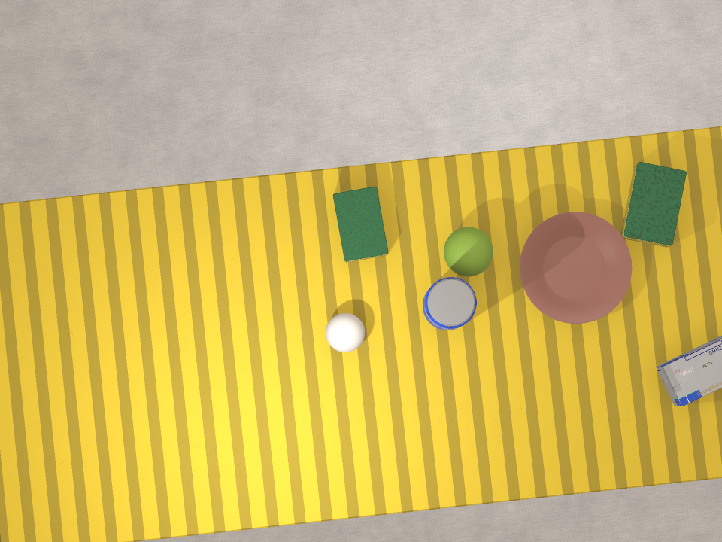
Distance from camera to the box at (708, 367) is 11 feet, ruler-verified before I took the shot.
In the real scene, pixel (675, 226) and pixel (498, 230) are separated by 1 foot, point to point.
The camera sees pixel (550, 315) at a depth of 11 feet.
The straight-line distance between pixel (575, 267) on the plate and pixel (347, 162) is 4 feet.
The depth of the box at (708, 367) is 11 feet.
